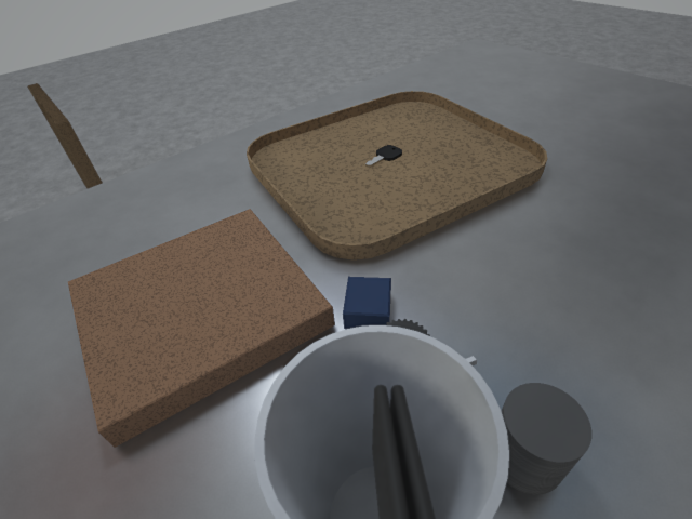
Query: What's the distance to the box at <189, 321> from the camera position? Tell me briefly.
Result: Its depth is about 0.276 metres.
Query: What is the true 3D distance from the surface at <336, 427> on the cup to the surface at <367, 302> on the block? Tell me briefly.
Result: 0.108 metres
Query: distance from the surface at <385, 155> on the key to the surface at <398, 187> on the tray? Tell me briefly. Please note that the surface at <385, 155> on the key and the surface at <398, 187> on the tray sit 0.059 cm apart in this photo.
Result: 0.059 cm can't be right. It looks like about 0.059 metres.
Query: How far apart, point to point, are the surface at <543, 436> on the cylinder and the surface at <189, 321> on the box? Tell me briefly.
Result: Somewhere around 0.216 metres.
